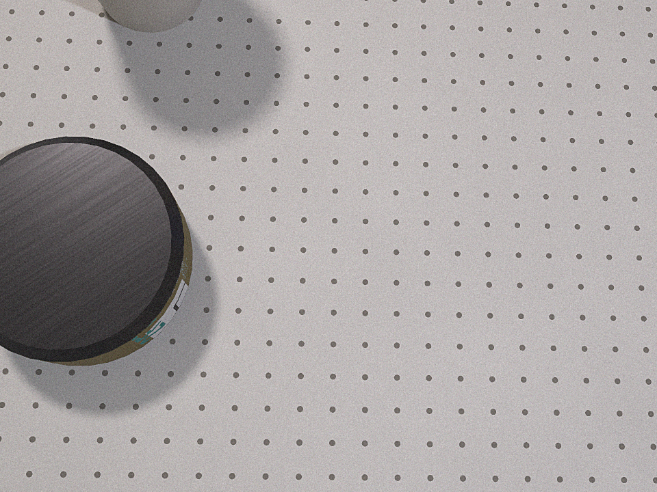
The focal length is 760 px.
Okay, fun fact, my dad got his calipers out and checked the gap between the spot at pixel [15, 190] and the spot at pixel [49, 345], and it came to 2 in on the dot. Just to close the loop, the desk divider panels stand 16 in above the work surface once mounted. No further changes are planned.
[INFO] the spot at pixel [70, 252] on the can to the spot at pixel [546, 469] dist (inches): 7
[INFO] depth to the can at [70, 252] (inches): 9
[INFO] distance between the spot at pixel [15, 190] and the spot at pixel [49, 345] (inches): 2
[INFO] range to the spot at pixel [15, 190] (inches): 9
